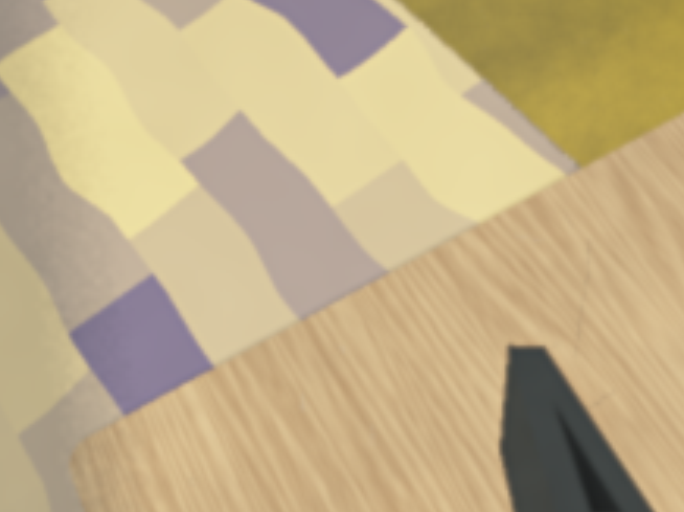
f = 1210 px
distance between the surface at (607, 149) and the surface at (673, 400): 1125 millimeters
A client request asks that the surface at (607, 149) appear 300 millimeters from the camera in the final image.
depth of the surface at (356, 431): 423 millimeters
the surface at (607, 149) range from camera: 1498 millimeters
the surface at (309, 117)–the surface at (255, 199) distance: 43 millimeters
